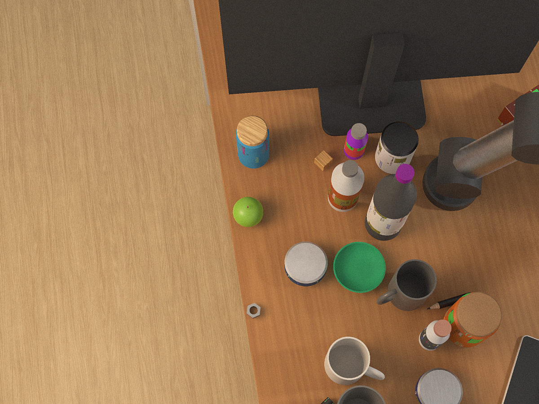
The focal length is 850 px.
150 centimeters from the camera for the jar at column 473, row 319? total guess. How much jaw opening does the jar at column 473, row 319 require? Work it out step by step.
Depth ≈ 157.2 cm
Edges: (450, 333), (497, 302)
Apparent span = √((497 - 450)² + (333 - 302)²) = 56 px
Actual span = depth × apparent span / focal length = 157.2 × 56 / 850 = 10.4 cm
